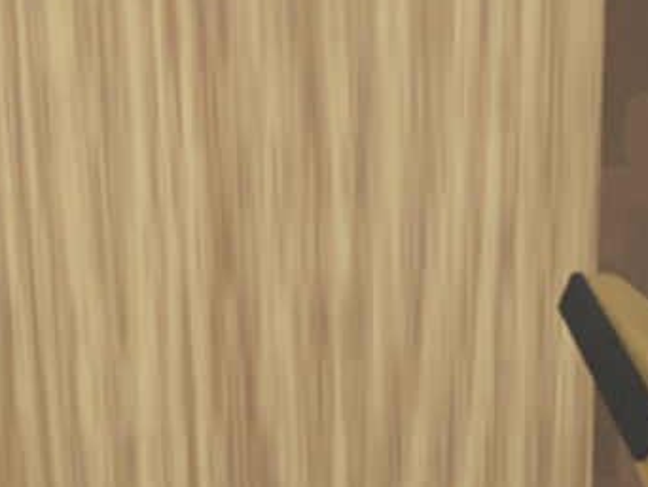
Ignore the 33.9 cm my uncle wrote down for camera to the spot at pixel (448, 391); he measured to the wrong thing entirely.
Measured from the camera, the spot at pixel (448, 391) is 30.4 cm away.
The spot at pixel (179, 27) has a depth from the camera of 26.6 cm.
